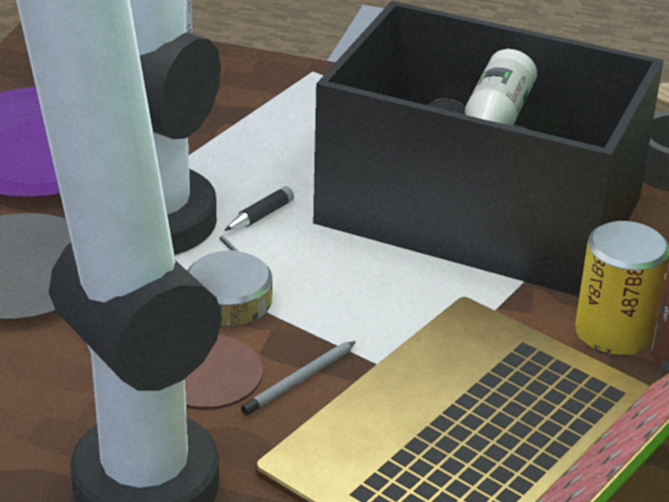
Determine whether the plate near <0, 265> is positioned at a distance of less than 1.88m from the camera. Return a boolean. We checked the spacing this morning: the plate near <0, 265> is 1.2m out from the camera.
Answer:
true
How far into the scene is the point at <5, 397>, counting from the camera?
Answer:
1.08m
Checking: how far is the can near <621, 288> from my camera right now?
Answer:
1.1m
